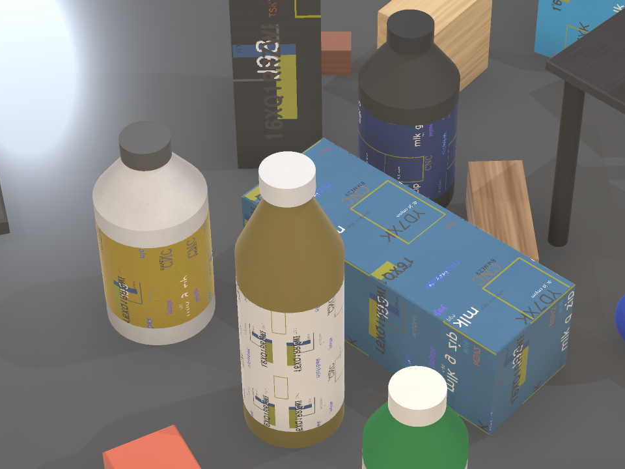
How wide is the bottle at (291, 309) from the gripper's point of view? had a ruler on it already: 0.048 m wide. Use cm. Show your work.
Actual size ≈ 4.8 cm (given)
Answer: 4.8 cm
